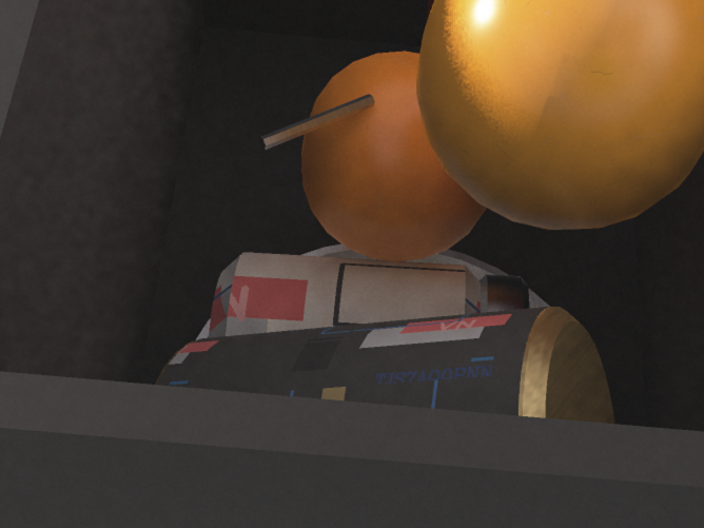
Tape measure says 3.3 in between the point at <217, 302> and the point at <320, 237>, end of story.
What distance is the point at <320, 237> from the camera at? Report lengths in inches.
Around 16.2 in
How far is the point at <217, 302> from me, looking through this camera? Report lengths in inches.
Around 13.2 in
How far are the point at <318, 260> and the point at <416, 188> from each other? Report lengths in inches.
Around 1.5 in
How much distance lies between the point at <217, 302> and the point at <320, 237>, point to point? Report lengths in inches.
3.3 in
